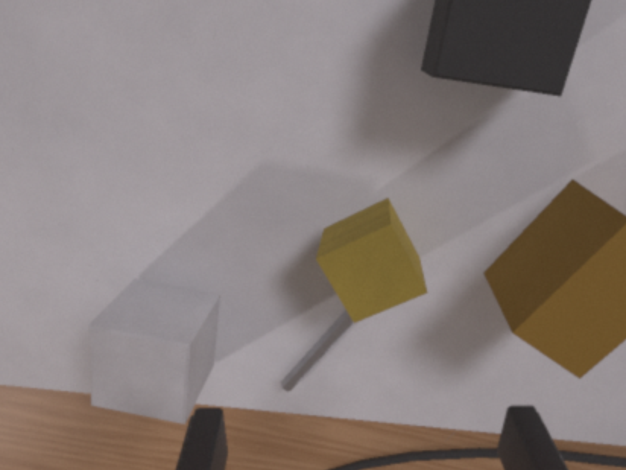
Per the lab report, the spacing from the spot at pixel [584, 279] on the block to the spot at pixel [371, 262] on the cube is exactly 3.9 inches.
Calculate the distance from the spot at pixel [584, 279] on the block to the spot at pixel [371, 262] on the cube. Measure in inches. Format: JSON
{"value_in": 3.9}
